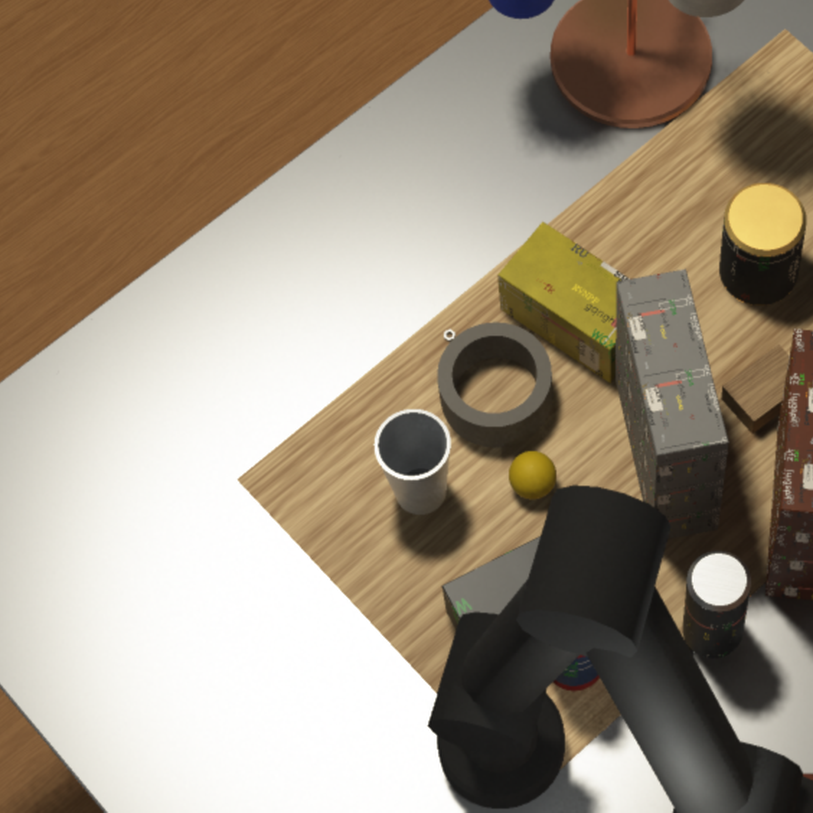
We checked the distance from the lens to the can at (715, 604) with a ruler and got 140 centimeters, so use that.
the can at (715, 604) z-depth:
140 centimeters
